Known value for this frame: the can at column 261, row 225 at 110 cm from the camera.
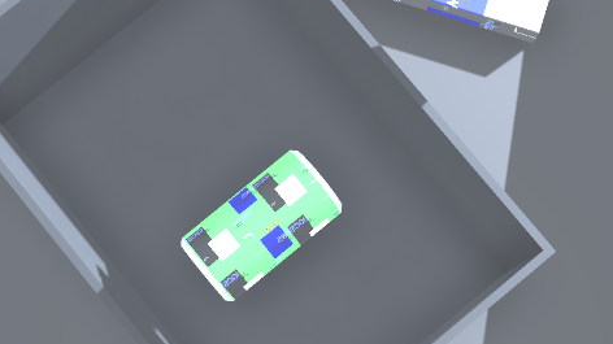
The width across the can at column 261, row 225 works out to 6.3 cm.
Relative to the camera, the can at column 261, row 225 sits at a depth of 110 cm.
